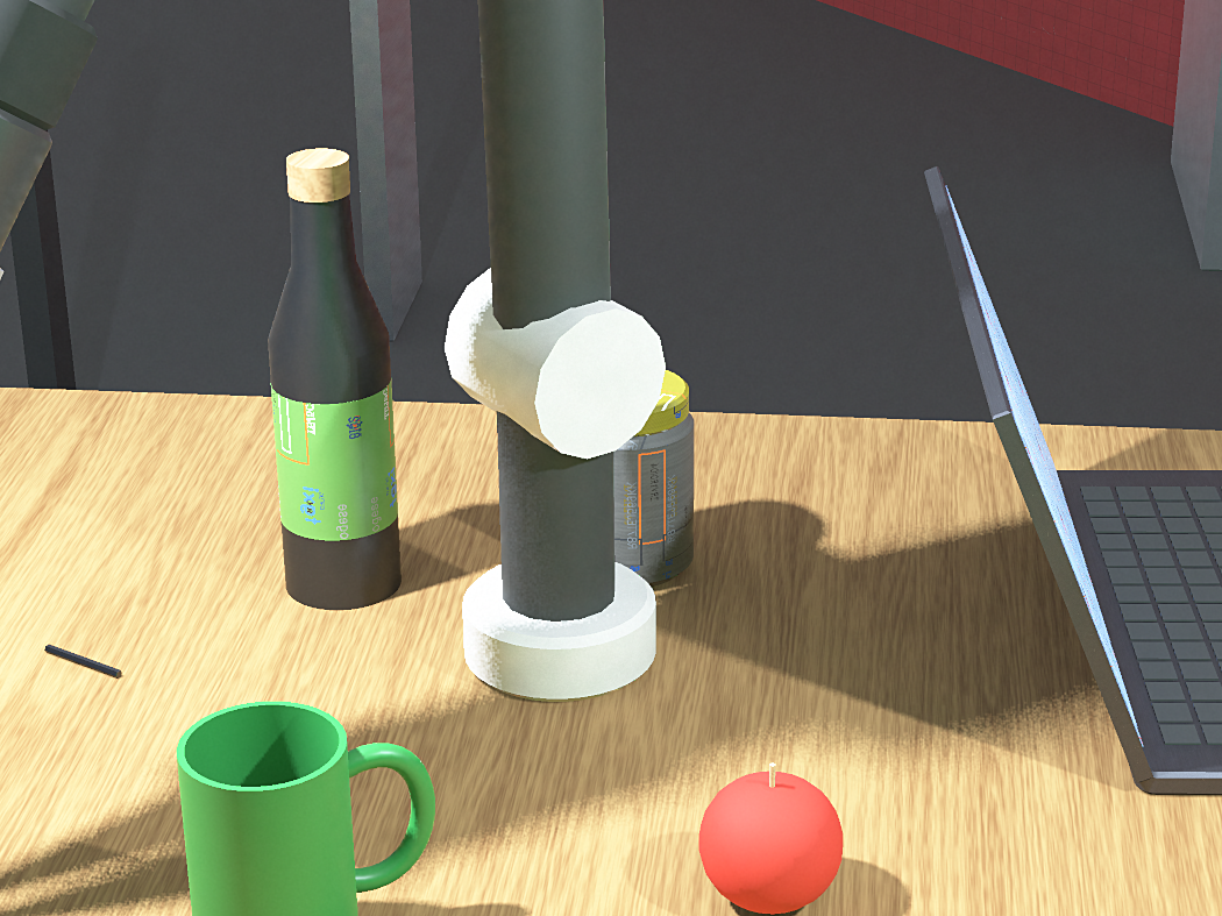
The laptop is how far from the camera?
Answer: 1264 mm
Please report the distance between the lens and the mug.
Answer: 972 mm
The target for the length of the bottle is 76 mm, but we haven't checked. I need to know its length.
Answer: 236 mm
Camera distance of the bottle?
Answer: 1242 mm
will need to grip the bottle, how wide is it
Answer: 58 mm
